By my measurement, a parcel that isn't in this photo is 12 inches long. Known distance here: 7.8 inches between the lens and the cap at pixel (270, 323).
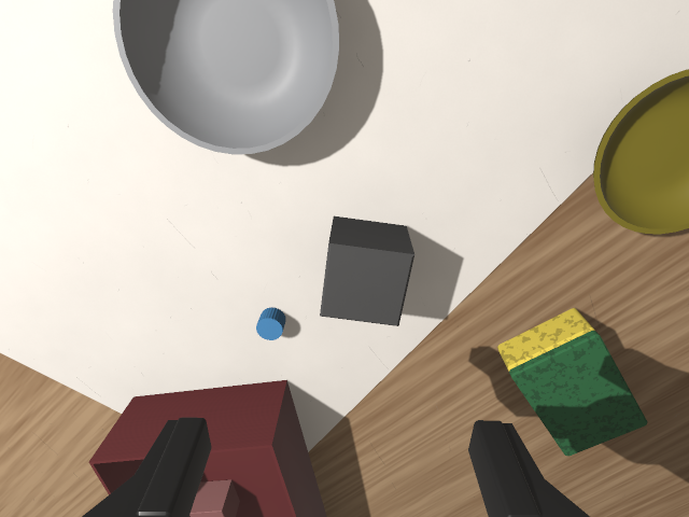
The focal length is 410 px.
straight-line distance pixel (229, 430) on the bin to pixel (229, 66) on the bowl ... 6.4 inches.
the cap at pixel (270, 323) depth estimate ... 7.8 inches.
